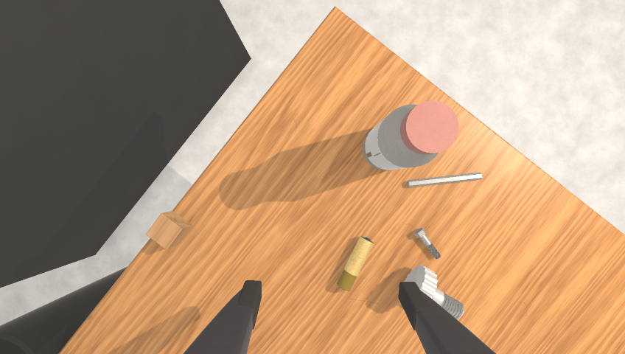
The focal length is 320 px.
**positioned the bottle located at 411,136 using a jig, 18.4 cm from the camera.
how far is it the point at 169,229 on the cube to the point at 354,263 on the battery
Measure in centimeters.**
17.2

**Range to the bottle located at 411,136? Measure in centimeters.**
18.4

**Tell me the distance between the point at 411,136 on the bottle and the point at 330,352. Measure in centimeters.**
23.5

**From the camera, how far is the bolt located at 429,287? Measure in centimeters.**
27.2

